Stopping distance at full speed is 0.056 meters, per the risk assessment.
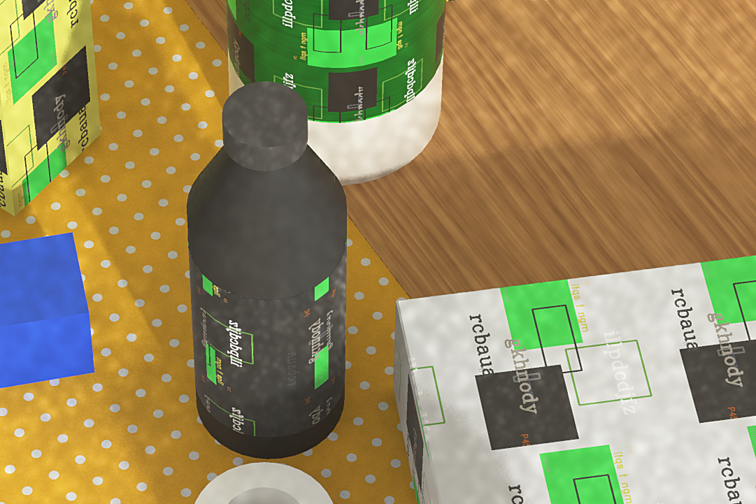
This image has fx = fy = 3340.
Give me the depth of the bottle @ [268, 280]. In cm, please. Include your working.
Physical span ≈ 5.7 cm
Endpoints: (189, 270), (346, 270)
Span in pixels = 346 - 189 = 157 px
Depth = focal length · physical span / span in pixels = 3340 · 5.7 / 157 = 121.3 cm
